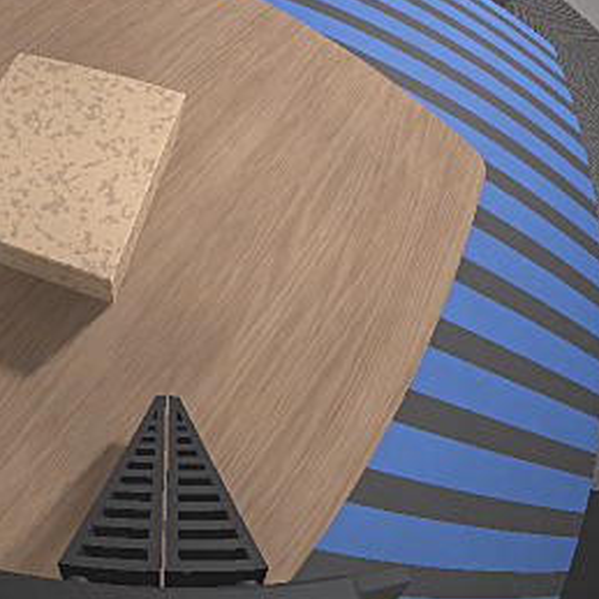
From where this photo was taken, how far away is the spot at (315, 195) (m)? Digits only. 0.218
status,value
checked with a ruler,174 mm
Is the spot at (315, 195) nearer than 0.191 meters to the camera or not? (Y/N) Y
